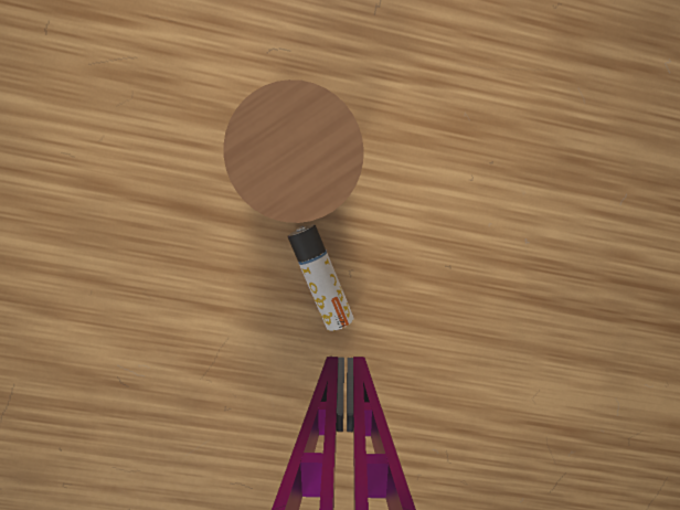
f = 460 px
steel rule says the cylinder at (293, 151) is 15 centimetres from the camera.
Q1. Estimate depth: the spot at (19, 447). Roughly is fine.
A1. about 23 centimetres

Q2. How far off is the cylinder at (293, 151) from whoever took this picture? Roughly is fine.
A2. 15 centimetres

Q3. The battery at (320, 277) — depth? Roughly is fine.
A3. about 21 centimetres

